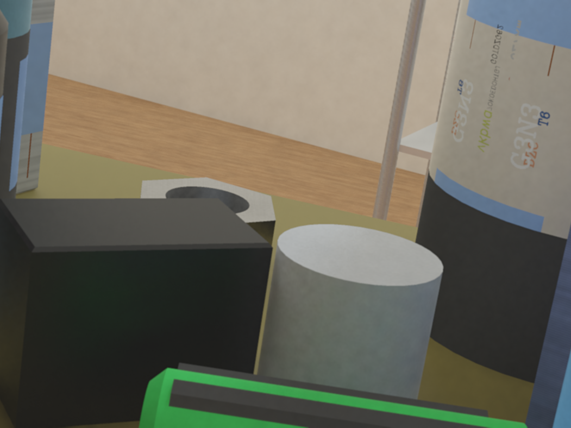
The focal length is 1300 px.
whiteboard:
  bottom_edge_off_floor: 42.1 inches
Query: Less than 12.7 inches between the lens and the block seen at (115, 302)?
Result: Yep
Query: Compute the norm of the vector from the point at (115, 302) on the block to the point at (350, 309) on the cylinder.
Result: Somewhere around 1.9 inches.
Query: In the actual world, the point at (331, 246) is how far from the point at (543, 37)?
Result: Roughly 3.1 inches in a straight line.
